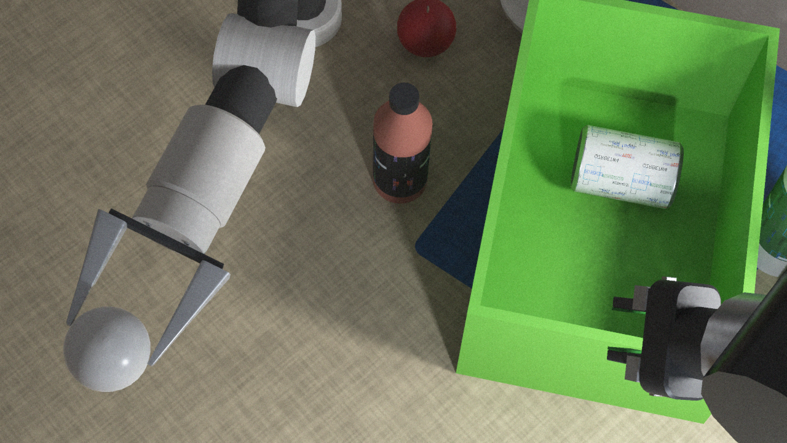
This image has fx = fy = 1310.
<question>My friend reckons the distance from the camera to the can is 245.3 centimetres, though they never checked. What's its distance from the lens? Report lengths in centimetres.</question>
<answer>about 139.8 centimetres</answer>
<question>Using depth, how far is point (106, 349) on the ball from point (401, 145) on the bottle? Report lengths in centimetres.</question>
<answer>about 44.8 centimetres</answer>
